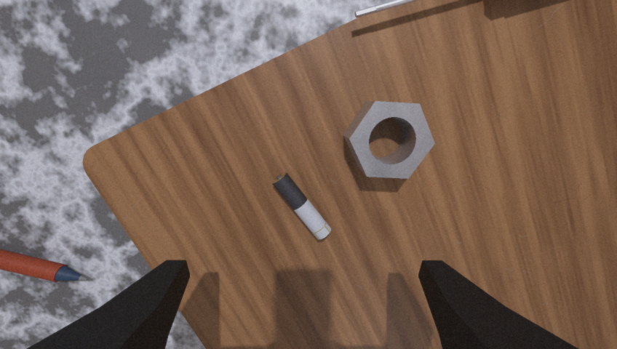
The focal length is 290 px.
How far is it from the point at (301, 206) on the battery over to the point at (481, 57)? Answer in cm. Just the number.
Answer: 12.8
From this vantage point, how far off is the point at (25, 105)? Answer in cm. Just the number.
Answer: 15.6
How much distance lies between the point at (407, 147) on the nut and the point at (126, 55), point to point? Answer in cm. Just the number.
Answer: 15.8
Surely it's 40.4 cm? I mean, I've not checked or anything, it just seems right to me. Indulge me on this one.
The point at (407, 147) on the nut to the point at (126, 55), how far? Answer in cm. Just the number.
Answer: 15.8
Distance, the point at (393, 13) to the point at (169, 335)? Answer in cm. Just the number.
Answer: 24.4
